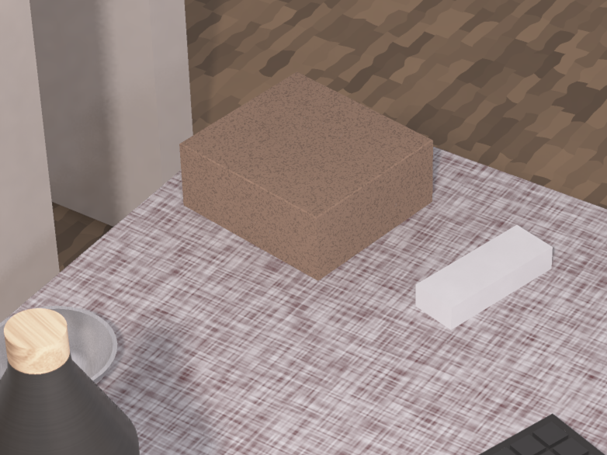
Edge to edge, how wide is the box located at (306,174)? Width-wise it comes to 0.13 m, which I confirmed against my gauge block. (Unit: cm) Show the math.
True size = 13.0 cm, as given
No estimate is needed, so the answer is 13.0 cm.
